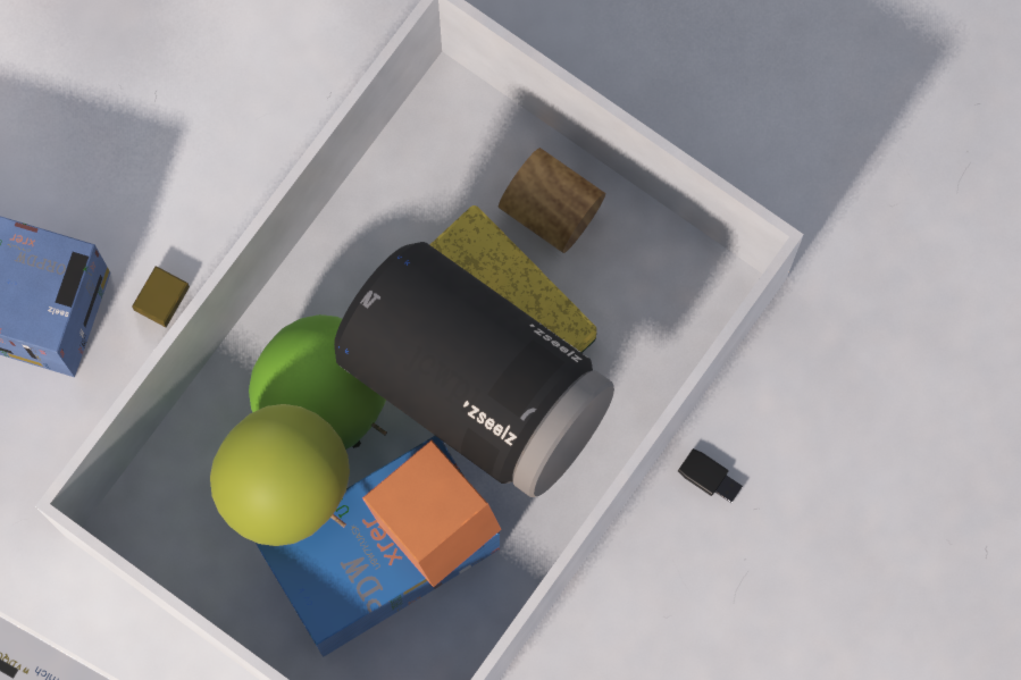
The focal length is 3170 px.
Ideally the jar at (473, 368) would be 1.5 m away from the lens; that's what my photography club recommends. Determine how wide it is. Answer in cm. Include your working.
Distance ~ 177.3 cm
Edges: (428, 430), (516, 307)
Span in pixels = sqrt((516 - 428)**2 + (430 - 307)**2) = 151 px
Physical span = distance * span in pixels / focal length = 177.3 * 151 / 3170 = 8.4 cm
